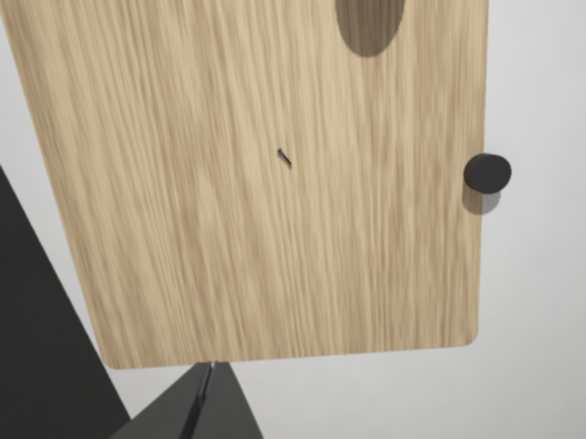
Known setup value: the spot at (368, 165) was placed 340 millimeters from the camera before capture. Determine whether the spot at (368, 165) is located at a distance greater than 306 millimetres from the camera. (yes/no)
Yes.
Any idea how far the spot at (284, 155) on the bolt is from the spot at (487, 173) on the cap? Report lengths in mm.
Approx. 183 millimetres.
